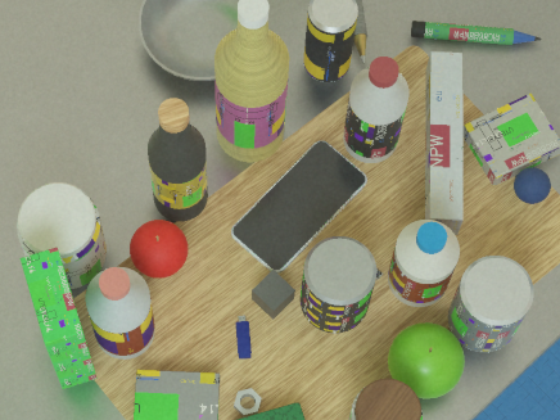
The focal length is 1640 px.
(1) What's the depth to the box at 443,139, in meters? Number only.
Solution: 1.79
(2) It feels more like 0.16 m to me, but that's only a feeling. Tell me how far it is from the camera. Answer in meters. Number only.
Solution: 1.79
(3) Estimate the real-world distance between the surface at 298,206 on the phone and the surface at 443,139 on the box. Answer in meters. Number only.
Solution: 0.17
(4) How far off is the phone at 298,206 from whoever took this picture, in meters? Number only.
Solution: 1.8
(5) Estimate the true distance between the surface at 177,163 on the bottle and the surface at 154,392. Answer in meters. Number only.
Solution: 0.24
